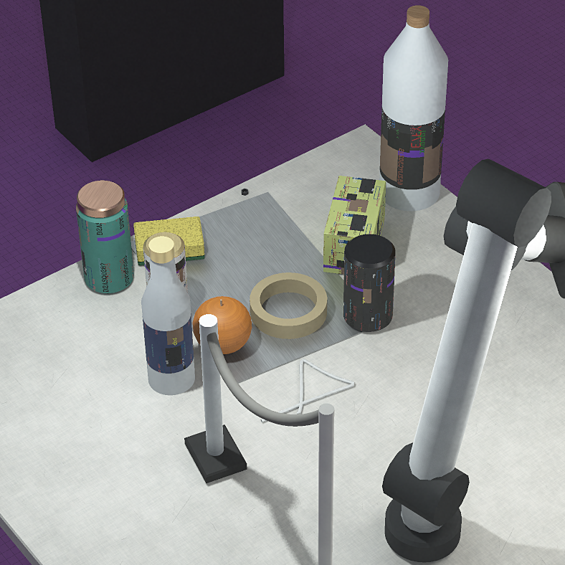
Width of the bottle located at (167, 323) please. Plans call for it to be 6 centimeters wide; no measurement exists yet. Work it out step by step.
Distance from the camera ≈ 218.8 cm
Opposite edges: (143, 317), (191, 314)
Span in pixels = √((191 - 143)² + (317 - 314)²) = 48 px
Focal length ≈ 1780 px
Real span = distance from the camera × span in pixels / focal length = 218.8 × 48 / 1780 = 5.9 cm
